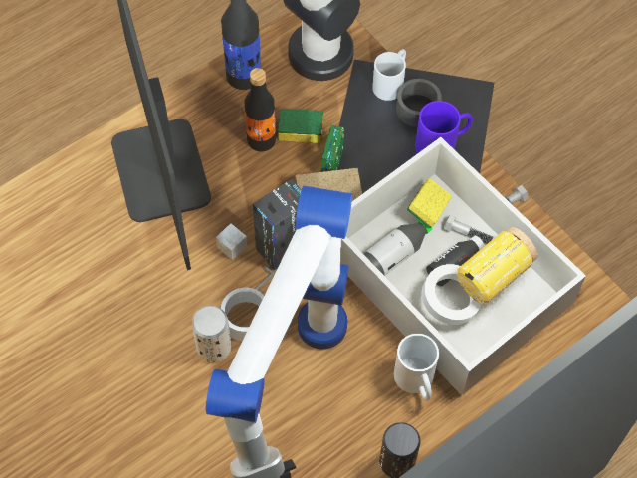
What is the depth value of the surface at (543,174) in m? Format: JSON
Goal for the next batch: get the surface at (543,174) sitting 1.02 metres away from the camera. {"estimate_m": 3.44}
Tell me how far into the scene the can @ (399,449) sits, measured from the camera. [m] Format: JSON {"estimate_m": 2.16}
